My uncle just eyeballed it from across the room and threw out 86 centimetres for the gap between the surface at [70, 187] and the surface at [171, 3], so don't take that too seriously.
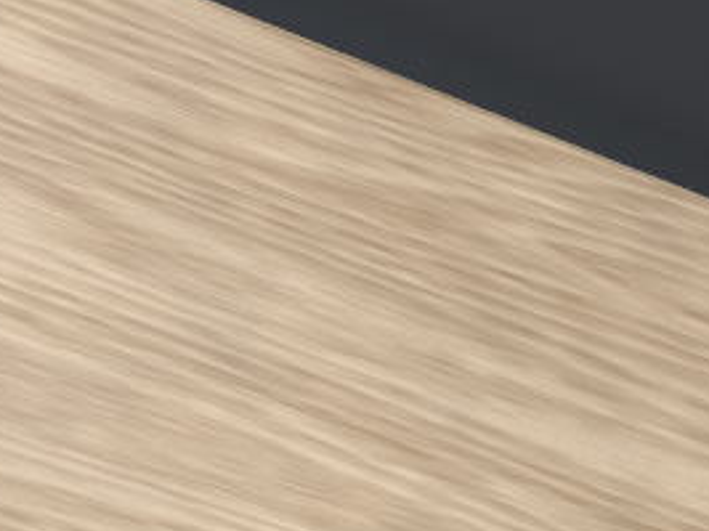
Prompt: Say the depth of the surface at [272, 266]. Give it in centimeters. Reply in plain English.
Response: The distance between the lens and the surface at [272, 266] is 28.2 centimetres.

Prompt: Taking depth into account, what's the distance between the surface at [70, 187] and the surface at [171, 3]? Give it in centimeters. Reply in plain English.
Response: Going straight from the surface at [70, 187] to the surface at [171, 3] covers 4.9 centimetres.

